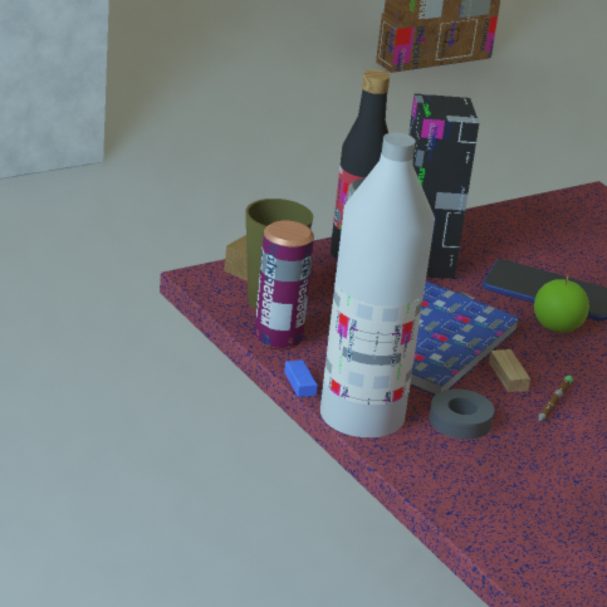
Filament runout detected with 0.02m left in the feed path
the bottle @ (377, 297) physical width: 0.08m
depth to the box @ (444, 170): 1.95m
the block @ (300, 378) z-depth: 1.76m
